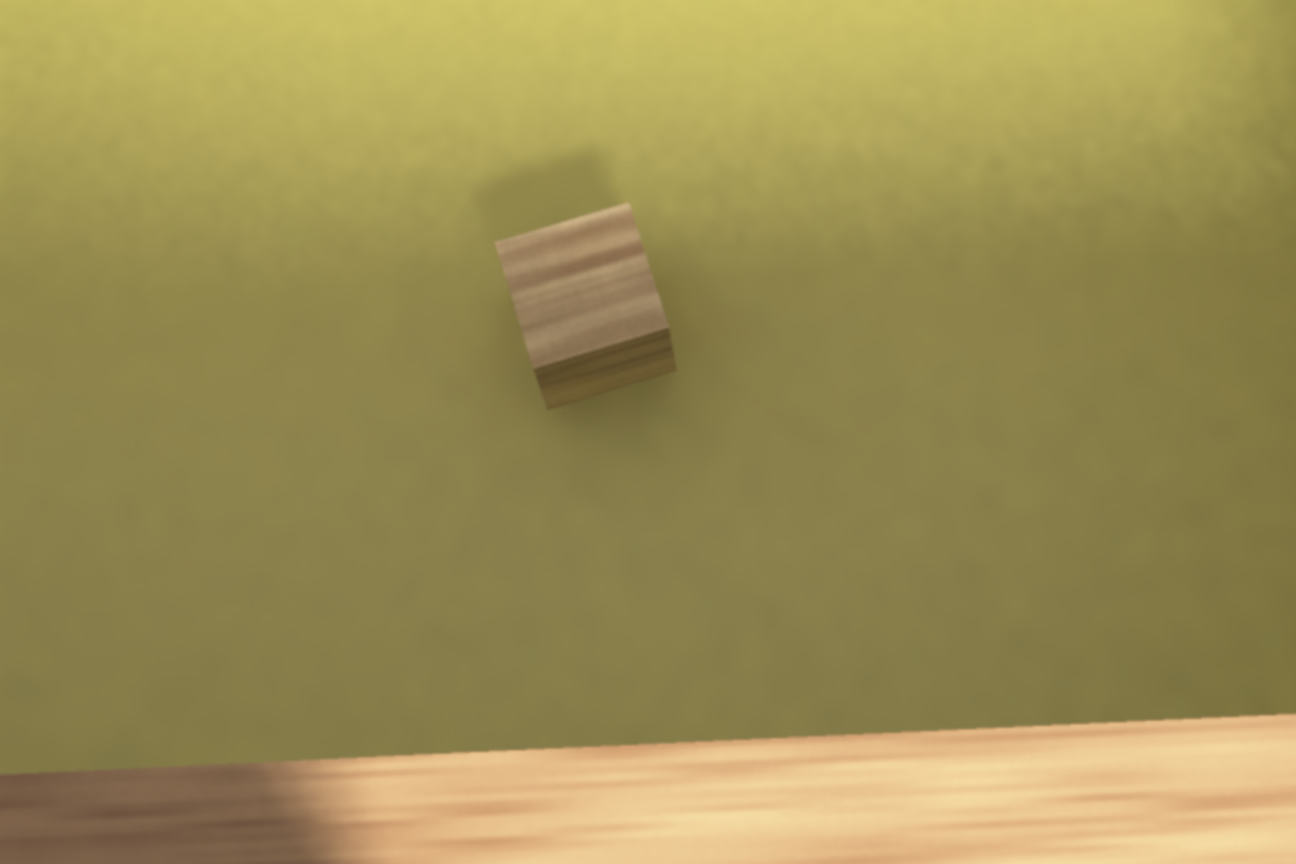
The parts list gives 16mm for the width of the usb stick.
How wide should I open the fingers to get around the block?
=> approx. 19mm
